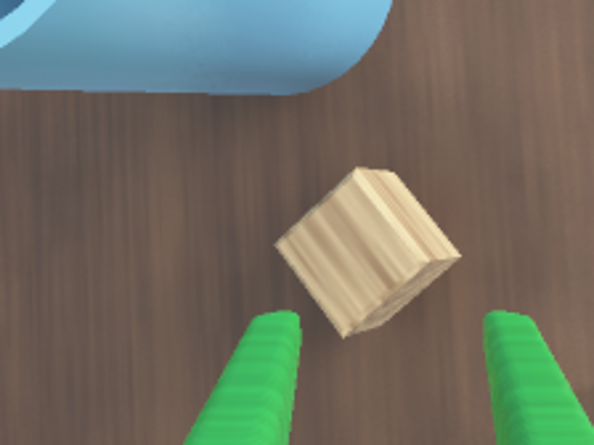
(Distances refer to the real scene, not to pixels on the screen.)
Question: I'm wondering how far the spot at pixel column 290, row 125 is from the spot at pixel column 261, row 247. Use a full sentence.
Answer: Going straight from the spot at pixel column 261, row 247 to the spot at pixel column 290, row 125 covers 28 mm.

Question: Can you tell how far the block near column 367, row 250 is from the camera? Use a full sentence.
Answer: The z-distance from the camera to the block near column 367, row 250 is 174 mm.

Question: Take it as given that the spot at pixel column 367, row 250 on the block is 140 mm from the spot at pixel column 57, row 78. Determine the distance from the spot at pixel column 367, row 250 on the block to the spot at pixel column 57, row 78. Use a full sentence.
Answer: The direct distance between the spot at pixel column 367, row 250 on the block and the spot at pixel column 57, row 78 works out to 140 mm.

